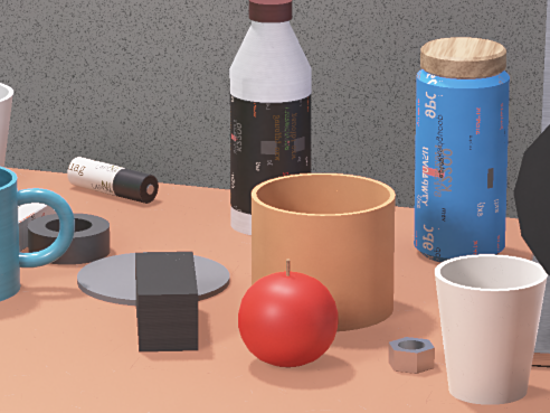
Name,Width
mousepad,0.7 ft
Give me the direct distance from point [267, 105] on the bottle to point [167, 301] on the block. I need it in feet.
0.8 ft
